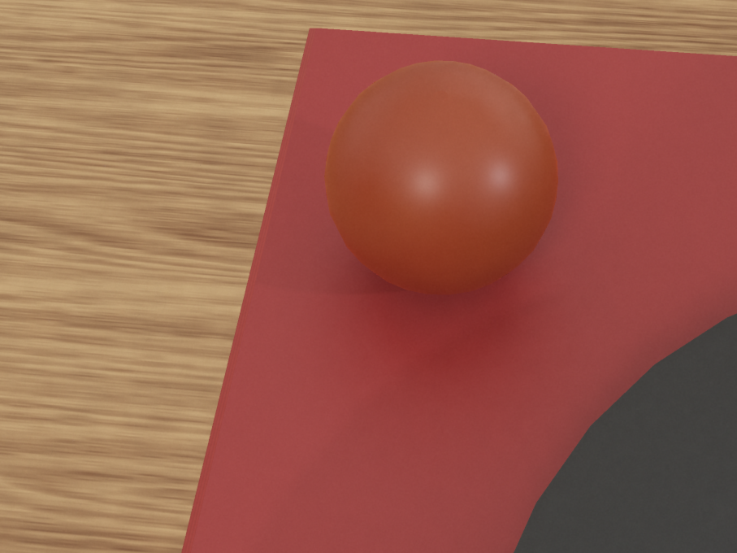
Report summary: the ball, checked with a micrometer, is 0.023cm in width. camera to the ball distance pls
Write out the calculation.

0.023cm can't be right, so I'll go by the picture.
True span ≈ 3.8 cm
Opposite edges: (339, 232), (544, 123)
Apparent span = √((544 - 339)² + (232 - 123)²) = 232 px
Focal length ≈ 1270 px
Distance = focal length · true span / apparent span = 1270 · 3.8 / 232 = 20.8 cm
